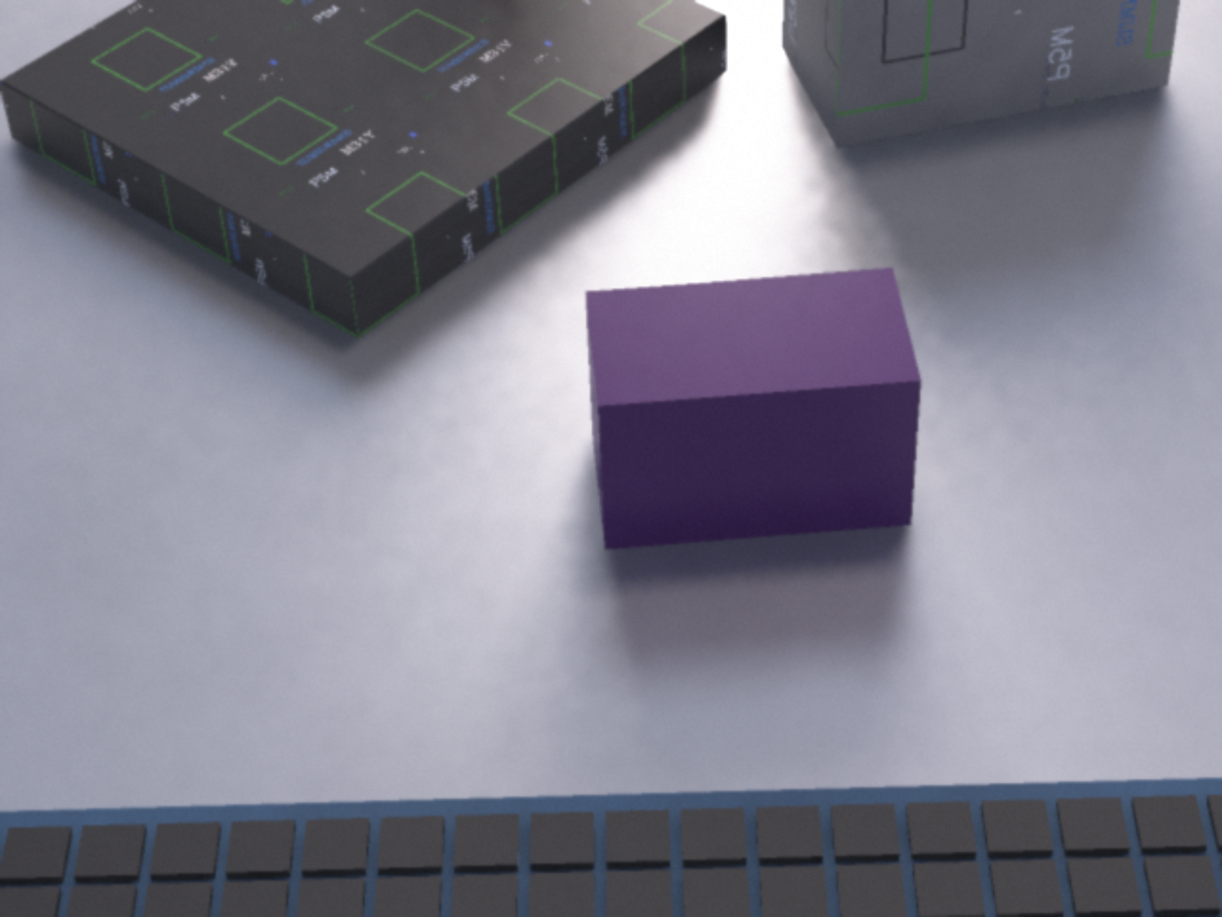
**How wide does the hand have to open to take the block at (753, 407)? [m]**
0.09 metres.

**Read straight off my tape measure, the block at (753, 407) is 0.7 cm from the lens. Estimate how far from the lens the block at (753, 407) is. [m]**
About 0.705 metres, going by the photo. Is 0.7 cm a typo?

